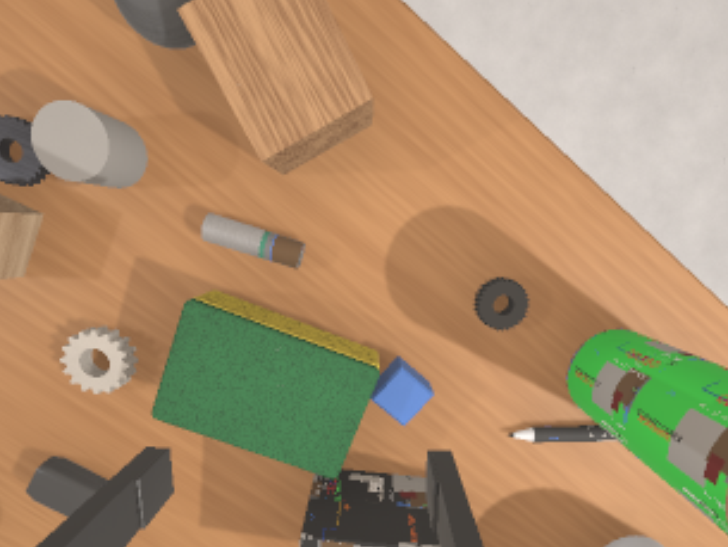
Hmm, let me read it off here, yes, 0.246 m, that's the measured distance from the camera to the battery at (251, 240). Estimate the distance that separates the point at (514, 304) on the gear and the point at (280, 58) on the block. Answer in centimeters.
It comes to 15.7 cm.

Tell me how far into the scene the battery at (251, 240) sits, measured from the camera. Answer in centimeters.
It's 24.6 cm away.

